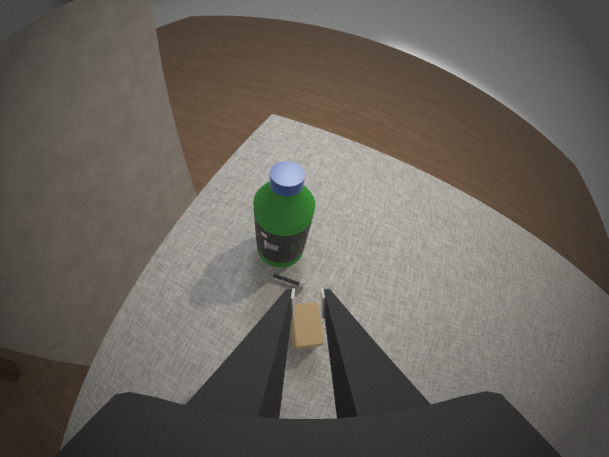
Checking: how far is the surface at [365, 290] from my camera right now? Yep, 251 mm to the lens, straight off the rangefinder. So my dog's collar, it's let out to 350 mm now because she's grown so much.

251 mm

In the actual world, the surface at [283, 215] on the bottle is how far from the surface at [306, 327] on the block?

92 mm

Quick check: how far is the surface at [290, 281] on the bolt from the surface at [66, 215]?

443 mm

